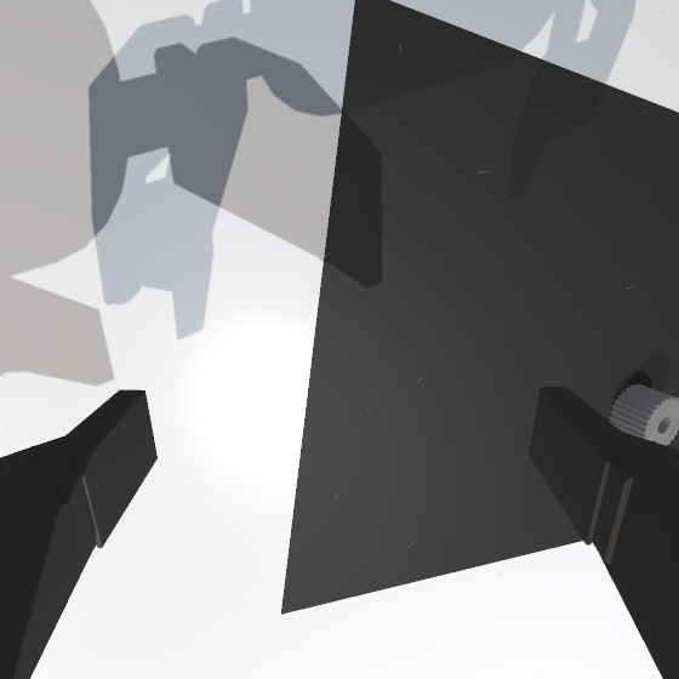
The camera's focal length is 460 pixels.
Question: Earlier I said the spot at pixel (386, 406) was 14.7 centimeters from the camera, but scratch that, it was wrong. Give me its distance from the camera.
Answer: Around 17.4 centimeters.

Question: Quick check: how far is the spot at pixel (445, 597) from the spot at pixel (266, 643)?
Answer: Straight line: 8.8 centimeters.

